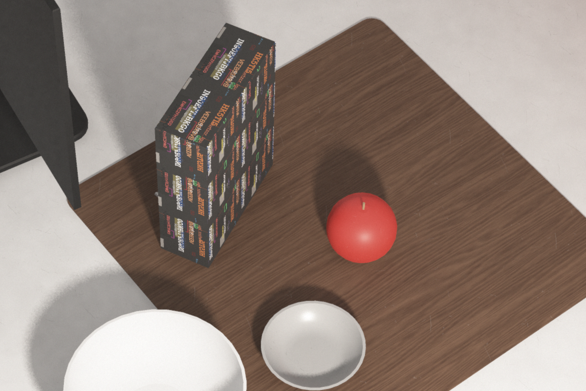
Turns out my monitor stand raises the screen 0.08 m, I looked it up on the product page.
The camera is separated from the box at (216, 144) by 2 m.
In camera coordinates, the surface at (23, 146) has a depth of 2.2 m.
